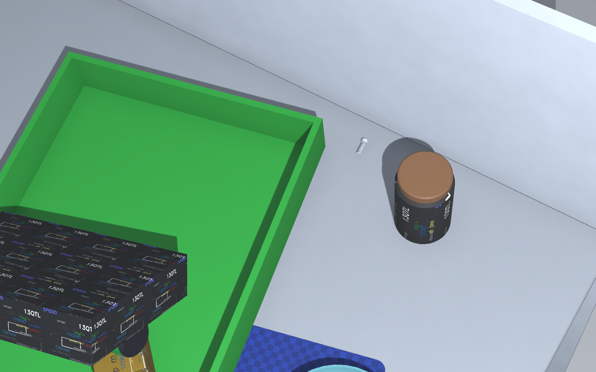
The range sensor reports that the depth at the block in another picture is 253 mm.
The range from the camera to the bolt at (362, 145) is 1483 mm.
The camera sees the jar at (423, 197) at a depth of 1293 mm.
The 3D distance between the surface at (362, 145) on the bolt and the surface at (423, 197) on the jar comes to 214 mm.
